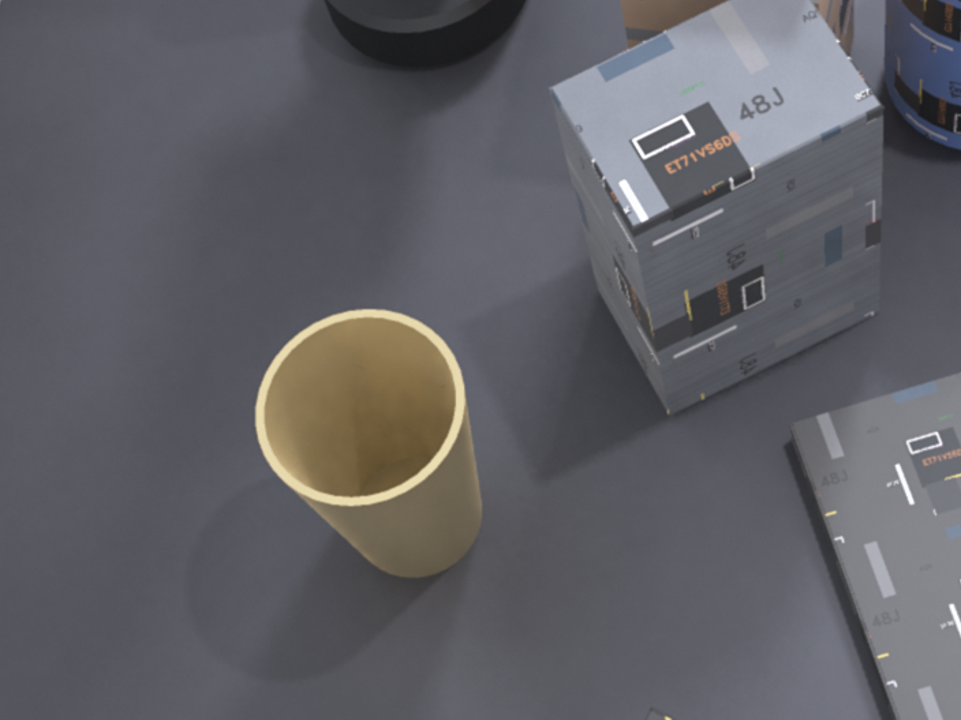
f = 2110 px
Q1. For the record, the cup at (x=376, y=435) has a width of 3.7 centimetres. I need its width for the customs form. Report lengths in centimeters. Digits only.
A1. 3.7

